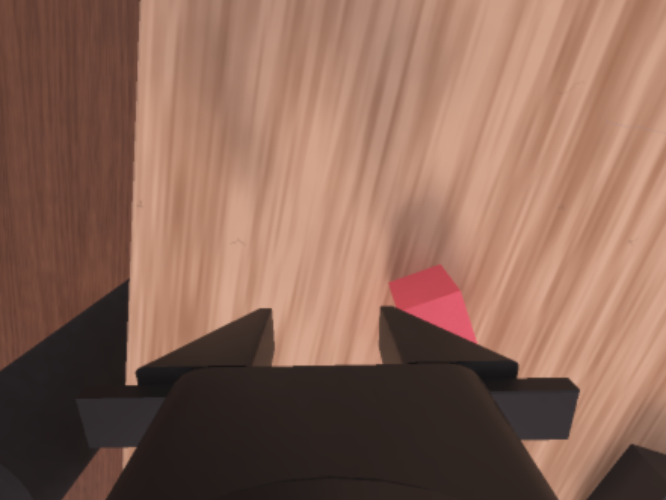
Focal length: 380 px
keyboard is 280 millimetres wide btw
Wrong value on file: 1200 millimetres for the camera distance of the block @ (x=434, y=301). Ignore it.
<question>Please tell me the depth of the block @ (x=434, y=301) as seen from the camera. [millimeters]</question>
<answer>147 millimetres</answer>
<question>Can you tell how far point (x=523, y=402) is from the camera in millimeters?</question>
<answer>94 millimetres</answer>
